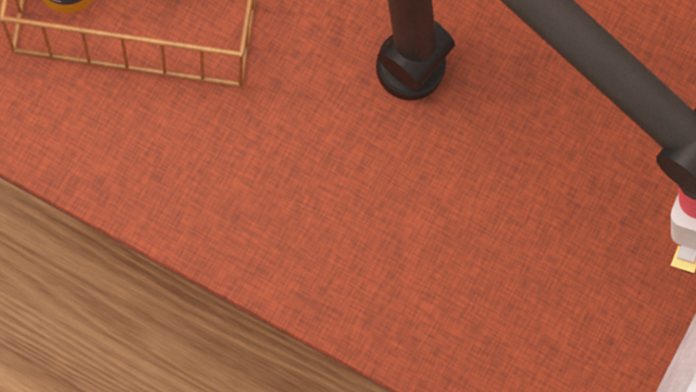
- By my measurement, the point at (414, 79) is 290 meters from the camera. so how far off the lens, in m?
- 290 meters can't be right. It looks like about 2.62 meters.
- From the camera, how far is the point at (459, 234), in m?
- 2.7 meters.
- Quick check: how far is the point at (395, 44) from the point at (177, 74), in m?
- Just about 0.3 meters.
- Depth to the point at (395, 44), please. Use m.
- Approximately 2.59 meters.
